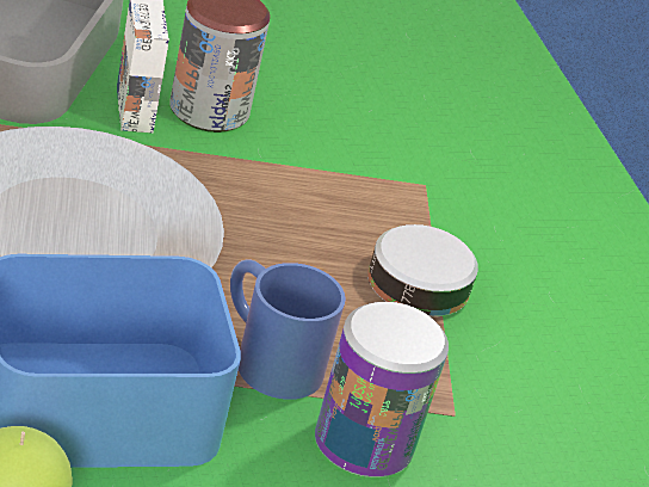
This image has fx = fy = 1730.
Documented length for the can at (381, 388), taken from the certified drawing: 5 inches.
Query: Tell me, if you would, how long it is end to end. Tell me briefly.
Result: 5 inches end to end.
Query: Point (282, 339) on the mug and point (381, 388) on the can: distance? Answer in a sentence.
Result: It comes to 4.1 inches.
